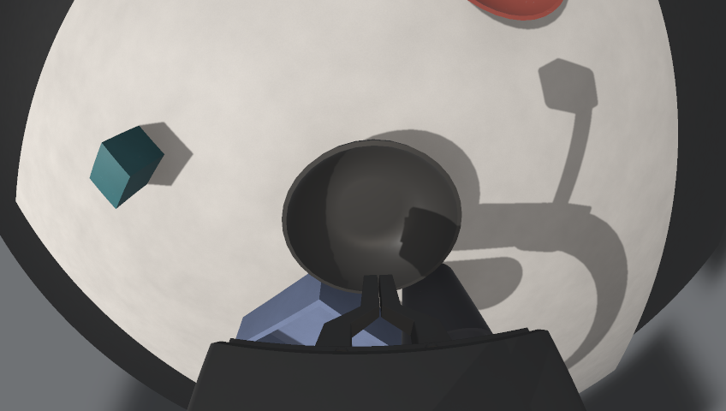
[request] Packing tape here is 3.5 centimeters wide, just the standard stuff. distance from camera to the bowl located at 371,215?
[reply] Along the camera's viewing axis, the bowl located at 371,215 is 20.7 centimeters out.
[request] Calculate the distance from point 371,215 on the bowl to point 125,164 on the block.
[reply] A string stretched from point 371,215 on the bowl to point 125,164 on the block would measure 18.8 centimeters.
